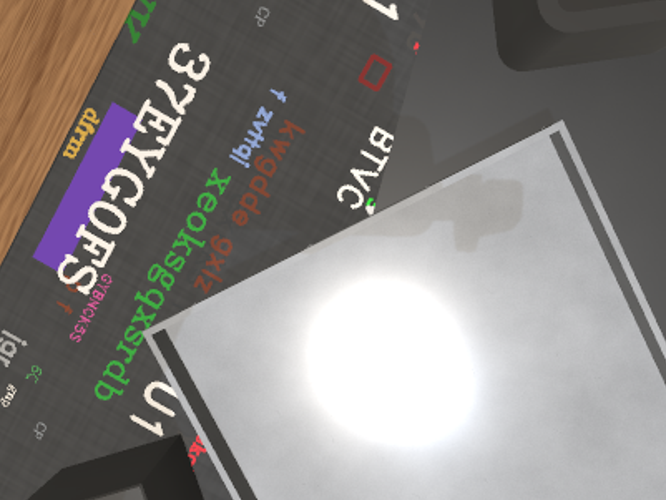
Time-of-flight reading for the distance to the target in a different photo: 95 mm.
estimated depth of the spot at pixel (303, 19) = 278 mm
